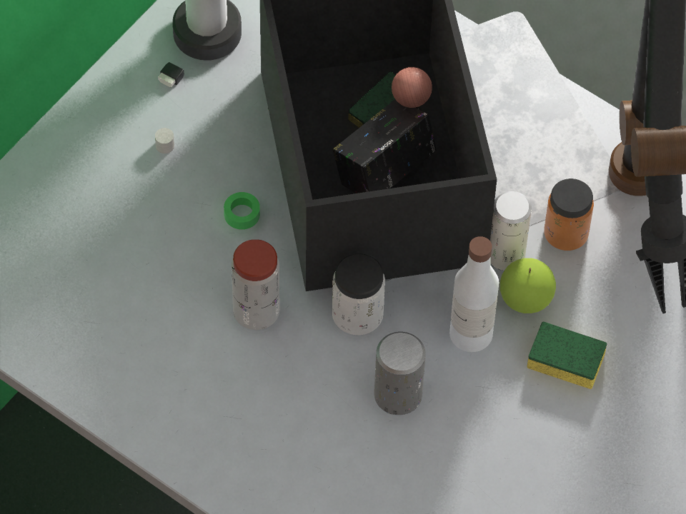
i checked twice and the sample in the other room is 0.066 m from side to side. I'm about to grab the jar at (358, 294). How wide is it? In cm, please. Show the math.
Distance ≈ 383.3 cm
Endpoints: (332, 294), (384, 294)
Size in pixels = 384 - 332 = 52 px
Focal length ≈ 2810 px
Actual size = distance * size in pixels / focal length = 383.3 * 52 / 2810 = 7.1 cm
